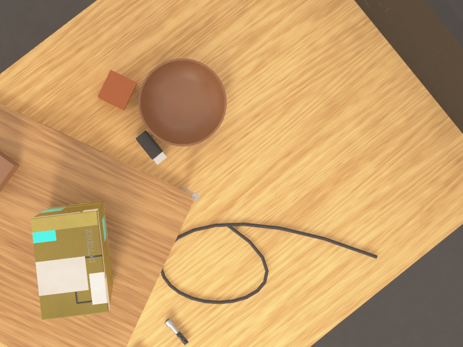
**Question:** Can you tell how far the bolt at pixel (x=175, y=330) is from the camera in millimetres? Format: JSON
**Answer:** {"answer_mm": 1059}

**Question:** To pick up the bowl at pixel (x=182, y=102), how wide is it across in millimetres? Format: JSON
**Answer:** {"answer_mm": 121}

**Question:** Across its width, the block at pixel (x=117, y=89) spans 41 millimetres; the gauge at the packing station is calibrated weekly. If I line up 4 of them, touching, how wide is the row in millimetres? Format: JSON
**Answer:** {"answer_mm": 164}

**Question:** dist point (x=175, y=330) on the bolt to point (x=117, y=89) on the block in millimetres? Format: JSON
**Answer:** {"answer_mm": 341}

